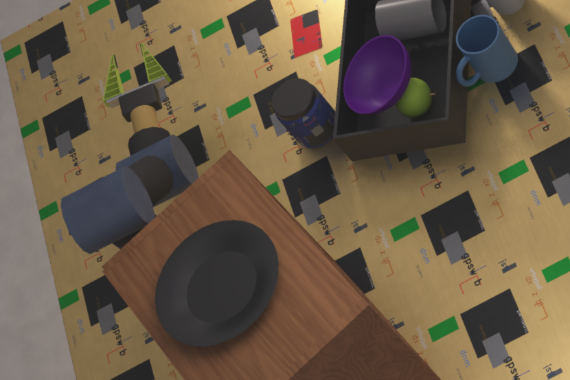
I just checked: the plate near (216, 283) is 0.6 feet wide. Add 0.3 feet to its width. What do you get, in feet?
0.9 feet.

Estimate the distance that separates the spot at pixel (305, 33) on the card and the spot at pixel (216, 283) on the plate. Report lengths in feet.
2.4 feet.

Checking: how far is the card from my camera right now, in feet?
10 feet.

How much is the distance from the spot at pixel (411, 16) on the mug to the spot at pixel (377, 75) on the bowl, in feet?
0.4 feet.

